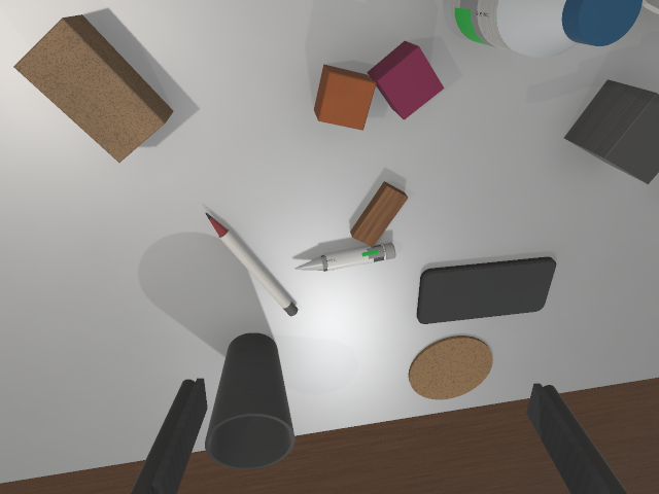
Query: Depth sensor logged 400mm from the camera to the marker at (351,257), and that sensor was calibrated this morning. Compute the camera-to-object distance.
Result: 400mm
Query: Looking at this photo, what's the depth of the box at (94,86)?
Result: roughly 279mm
